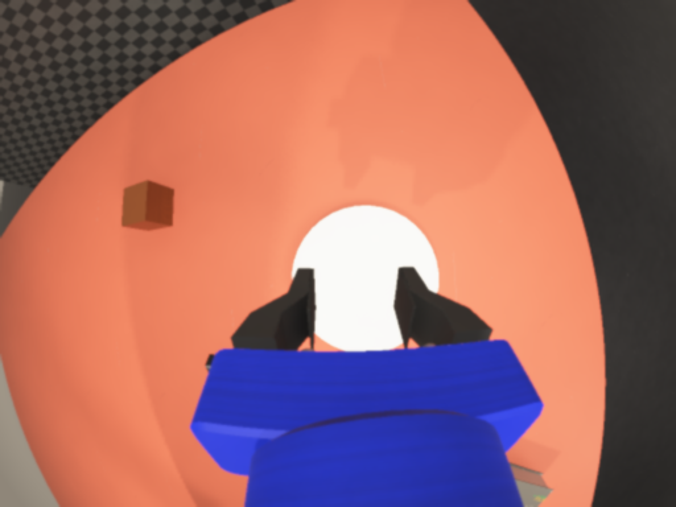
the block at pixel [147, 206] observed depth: 19 centimetres
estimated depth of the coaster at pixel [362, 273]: 18.1 centimetres
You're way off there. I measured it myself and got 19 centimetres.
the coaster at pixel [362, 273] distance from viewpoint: 19 centimetres
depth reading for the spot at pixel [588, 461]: 14.3 centimetres
